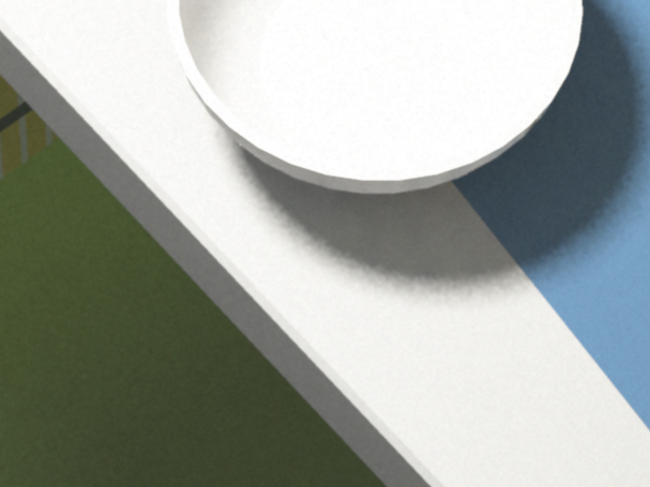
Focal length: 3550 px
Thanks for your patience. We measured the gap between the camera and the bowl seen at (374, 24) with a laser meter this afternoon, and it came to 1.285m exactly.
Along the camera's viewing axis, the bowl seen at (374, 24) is 1.285m out.
